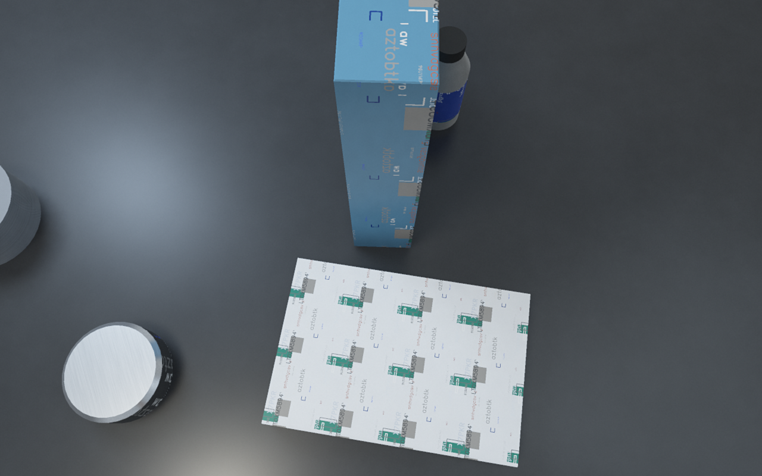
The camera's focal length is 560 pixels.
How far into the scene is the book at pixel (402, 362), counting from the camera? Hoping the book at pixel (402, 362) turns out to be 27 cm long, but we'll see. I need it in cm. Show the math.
True size ≈ 21.2 cm
Edges: (280, 339), (523, 380)
Size in the image = sqrt((523 - 280)^2 + (380 - 339)^2) = 246 px
Distance from the camera = focal length * true size / size in the image = 560 * 21.2 / 246 = 48.3 cm
